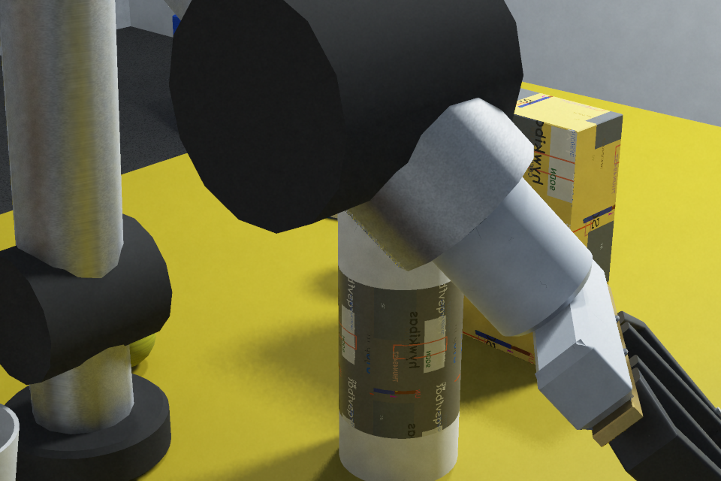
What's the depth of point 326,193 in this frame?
about 45.6 centimeters
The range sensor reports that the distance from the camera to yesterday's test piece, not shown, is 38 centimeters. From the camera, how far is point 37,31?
about 78.6 centimeters
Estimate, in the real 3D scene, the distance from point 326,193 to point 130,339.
about 48.7 centimeters
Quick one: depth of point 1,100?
about 403 centimeters
